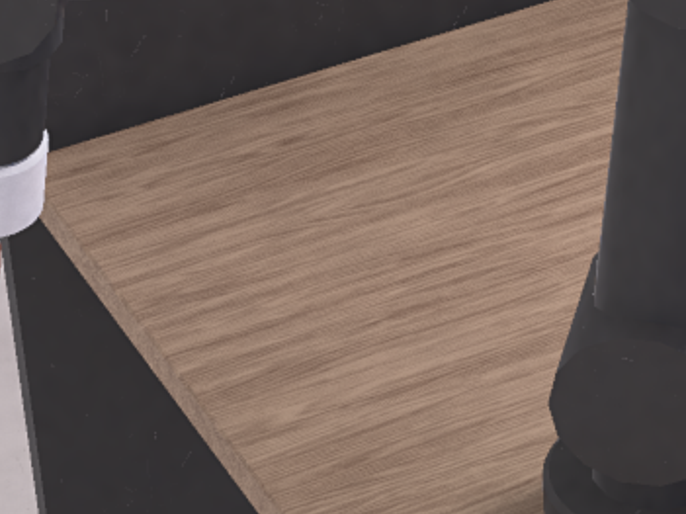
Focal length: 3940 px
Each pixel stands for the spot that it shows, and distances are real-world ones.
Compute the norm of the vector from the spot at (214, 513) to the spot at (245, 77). 0.38 meters
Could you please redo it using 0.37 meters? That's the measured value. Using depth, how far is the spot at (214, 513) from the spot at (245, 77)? 0.37 meters
